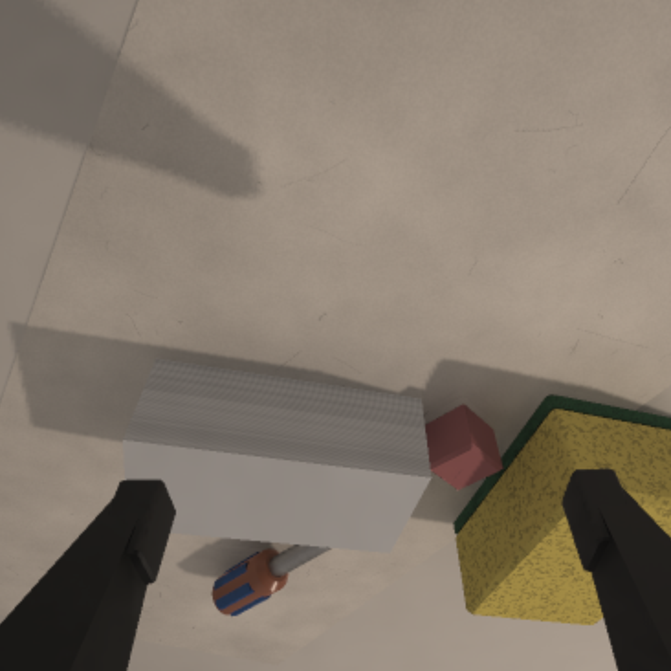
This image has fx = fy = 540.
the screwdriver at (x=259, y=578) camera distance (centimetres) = 25.5
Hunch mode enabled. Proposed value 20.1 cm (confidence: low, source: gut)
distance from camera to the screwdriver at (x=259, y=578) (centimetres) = 25.5
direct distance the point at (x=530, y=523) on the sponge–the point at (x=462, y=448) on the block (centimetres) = 3.7
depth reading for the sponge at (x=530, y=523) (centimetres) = 18.8
